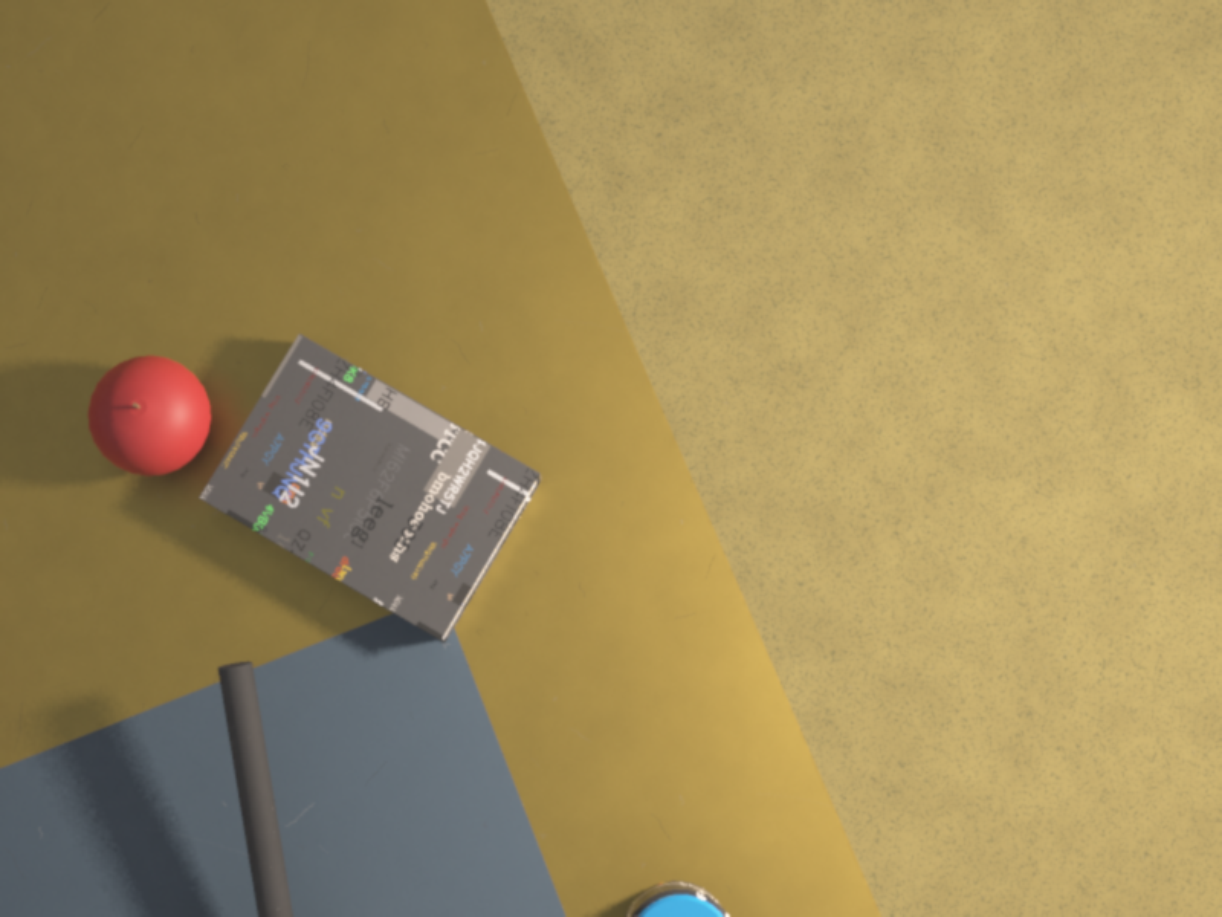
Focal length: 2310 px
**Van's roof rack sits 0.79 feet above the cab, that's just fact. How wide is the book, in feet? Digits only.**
0.4

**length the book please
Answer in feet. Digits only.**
0.6

